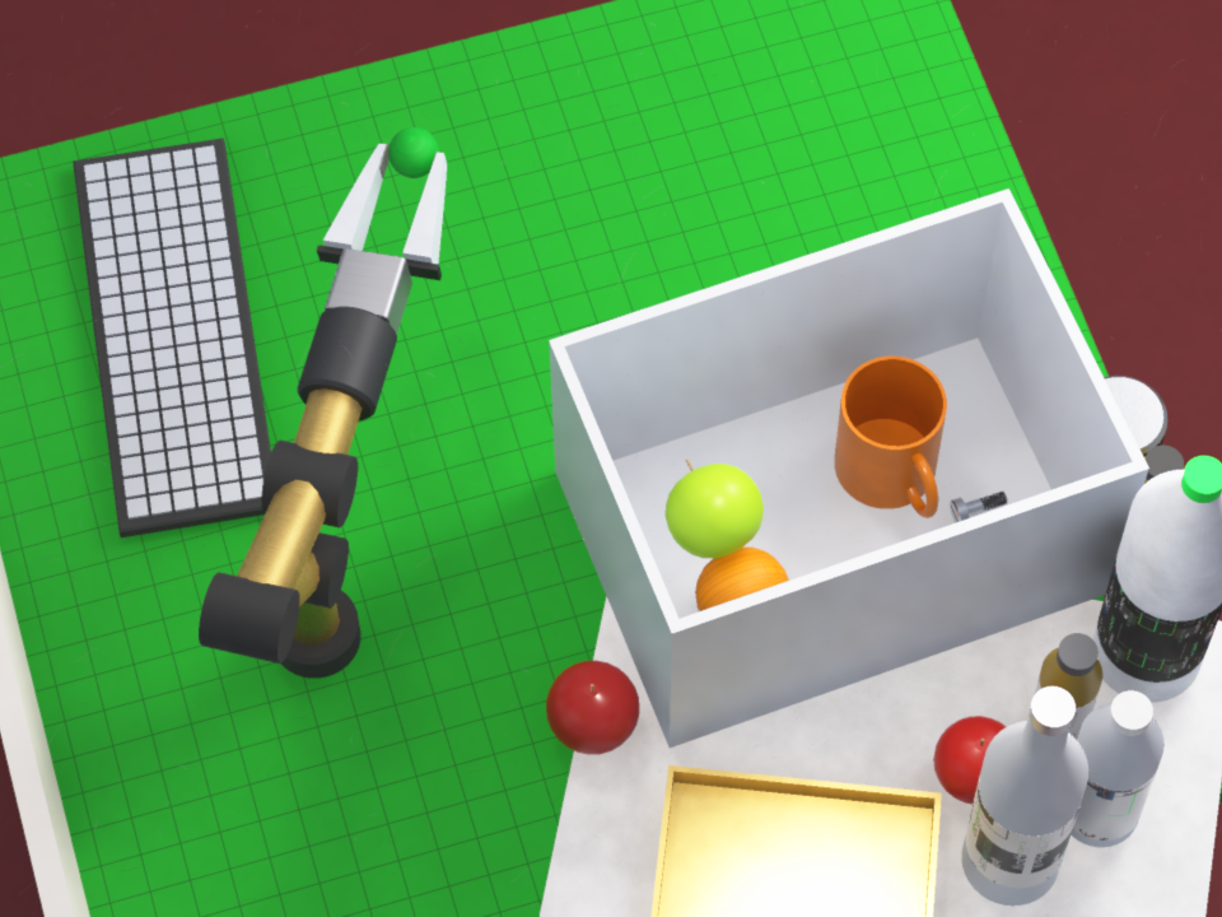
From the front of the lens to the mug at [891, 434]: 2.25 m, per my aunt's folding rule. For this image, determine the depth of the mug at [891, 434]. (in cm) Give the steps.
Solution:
Distance = 225.0 cm (as stated)
No estimate is needed, so the answer is 225.0 cm.
